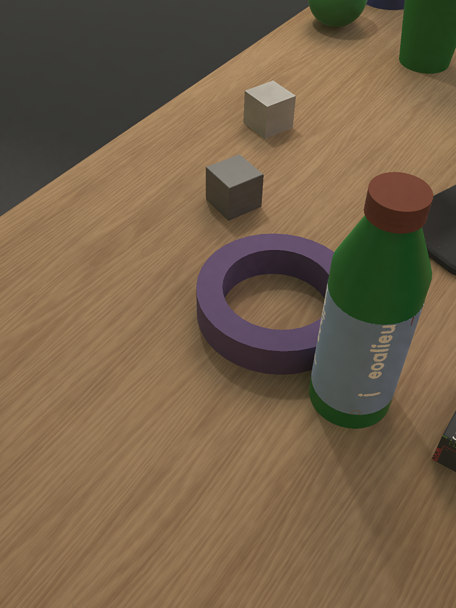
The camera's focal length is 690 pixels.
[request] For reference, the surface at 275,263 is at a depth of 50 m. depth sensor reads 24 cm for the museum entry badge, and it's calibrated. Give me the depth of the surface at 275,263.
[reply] It looks closer to 50 cm, so I'd double-check that 50 m.
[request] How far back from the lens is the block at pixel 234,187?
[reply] ~53 cm.
